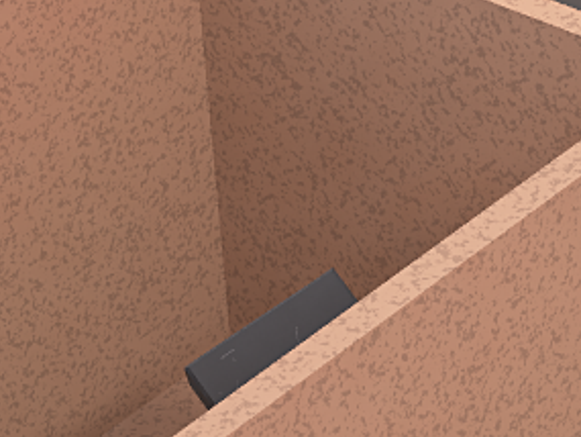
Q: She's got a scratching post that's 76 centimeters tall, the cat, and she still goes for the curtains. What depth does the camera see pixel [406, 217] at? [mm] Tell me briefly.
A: The range from the camera to pixel [406, 217] is 1181 mm.
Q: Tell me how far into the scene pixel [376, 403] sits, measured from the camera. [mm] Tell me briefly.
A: Pixel [376, 403] sits 997 mm from the camera.
